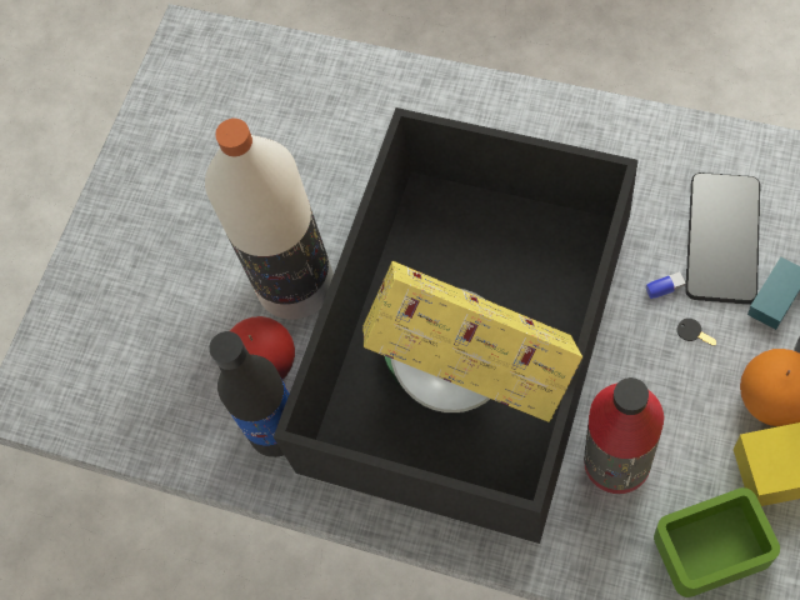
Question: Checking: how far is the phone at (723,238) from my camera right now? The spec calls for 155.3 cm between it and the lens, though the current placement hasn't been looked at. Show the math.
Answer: Physical size ≈ 7.2 cm
Edges: (689, 236), (758, 240)
Size in pixels = √((758 - 689)² + (240 - 236)²) = 69 px
Focal length ≈ 1220 px
Distance from the camera = focal length · physical size / size in pixels = 1220 · 7.2 / 69 = 127.3 cm
